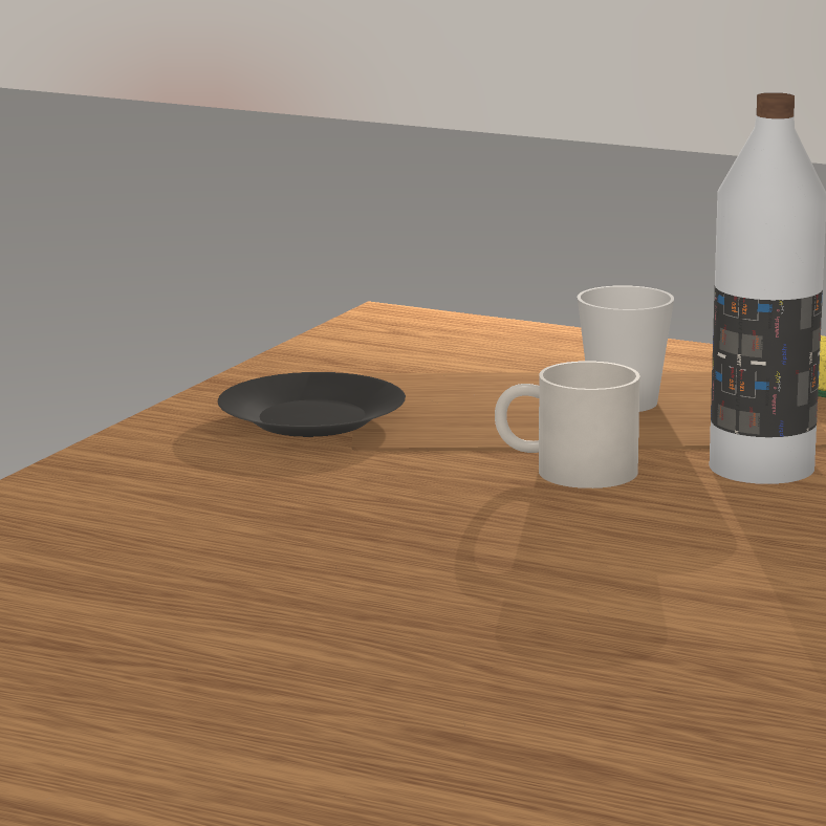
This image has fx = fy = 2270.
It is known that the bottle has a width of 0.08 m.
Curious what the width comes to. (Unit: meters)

0.08 m

